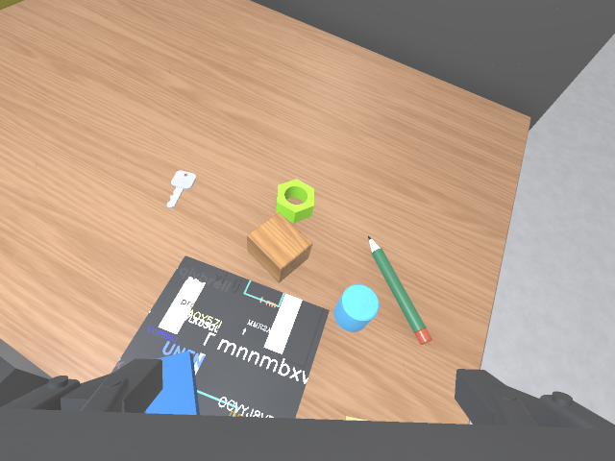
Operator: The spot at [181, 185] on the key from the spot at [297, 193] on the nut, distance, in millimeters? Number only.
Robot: 124
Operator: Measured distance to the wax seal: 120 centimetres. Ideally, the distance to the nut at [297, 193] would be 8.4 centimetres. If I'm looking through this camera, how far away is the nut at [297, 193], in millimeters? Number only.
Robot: 374
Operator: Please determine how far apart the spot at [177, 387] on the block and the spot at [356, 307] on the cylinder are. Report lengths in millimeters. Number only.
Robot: 147
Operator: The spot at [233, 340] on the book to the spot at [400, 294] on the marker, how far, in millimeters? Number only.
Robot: 157
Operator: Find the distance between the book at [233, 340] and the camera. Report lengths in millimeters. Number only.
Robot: 279
